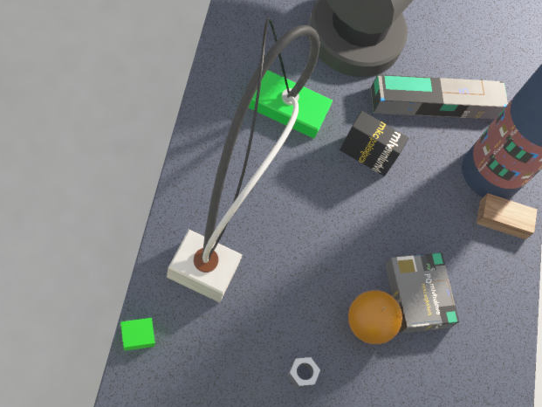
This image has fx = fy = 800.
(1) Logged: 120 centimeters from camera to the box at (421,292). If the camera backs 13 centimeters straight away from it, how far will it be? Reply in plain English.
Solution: That comes to 133 centimeters.
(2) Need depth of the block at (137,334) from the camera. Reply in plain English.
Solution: The camera is 111.6 centimeters from the block at (137,334).
